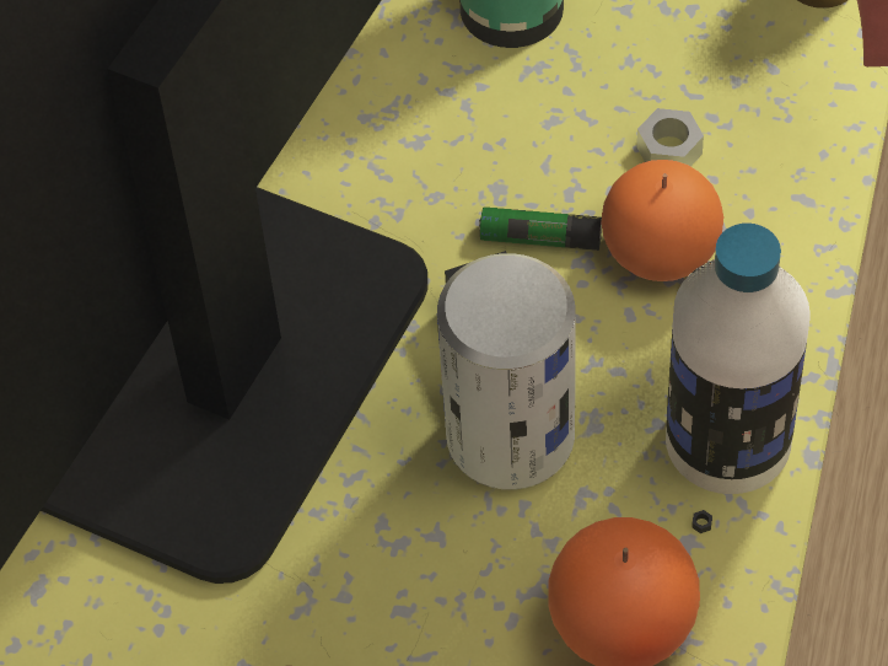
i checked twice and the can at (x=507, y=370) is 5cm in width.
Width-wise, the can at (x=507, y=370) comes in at 5cm.
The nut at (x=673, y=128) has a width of 3cm.
